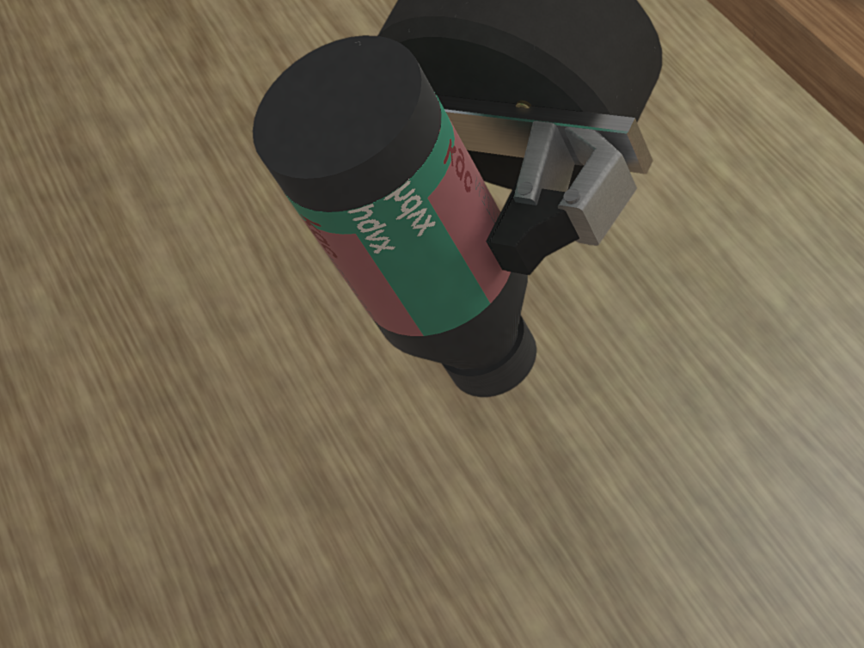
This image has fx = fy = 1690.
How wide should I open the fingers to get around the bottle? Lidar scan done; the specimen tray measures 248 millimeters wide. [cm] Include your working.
Depth ≈ 48.0 cm
Edge pixels: (337, 269), (479, 174)
Apparent size = sqrt((479 - 337)^2 + (269 - 174)^2) = 171 px
Real size = depth * apparent size / focal length = 48.0 * 171 / 1690 = 4.9 cm
